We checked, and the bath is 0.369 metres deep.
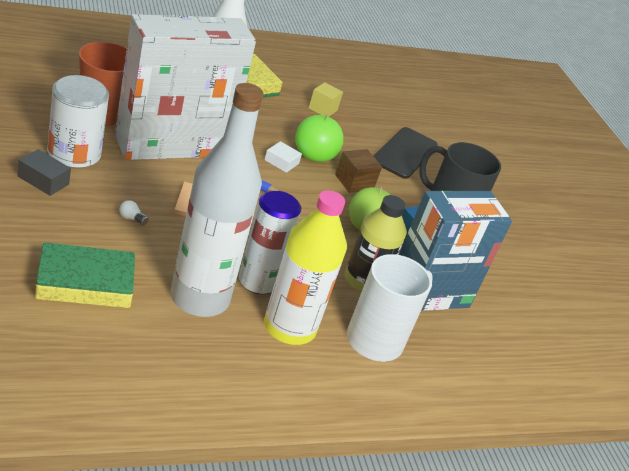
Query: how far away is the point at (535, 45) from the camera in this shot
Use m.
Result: 4.343
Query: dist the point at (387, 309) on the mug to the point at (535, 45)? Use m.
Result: 3.531
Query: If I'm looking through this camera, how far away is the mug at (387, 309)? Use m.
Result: 1.09
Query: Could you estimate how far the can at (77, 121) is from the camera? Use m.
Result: 1.232
